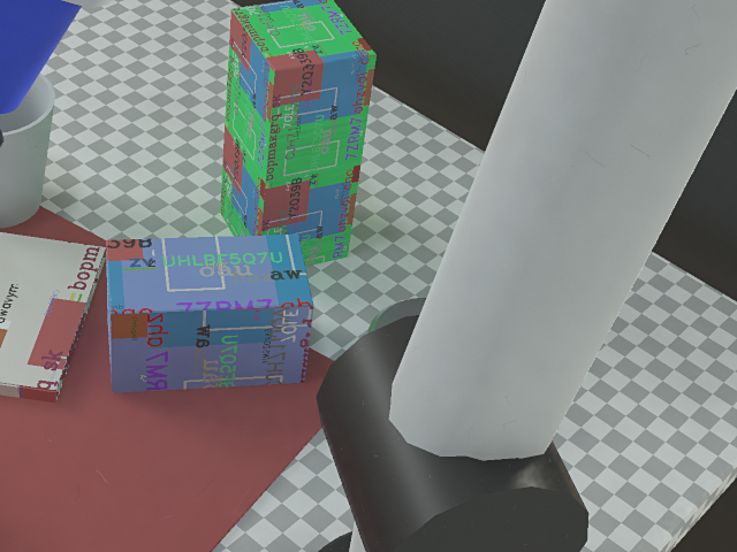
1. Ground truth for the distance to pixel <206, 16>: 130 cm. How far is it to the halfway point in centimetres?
65 cm
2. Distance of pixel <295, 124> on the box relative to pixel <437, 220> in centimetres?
About 20.5 cm
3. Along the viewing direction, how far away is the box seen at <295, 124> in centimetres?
About 95.2 cm
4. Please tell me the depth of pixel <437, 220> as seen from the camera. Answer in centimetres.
About 111.6 cm
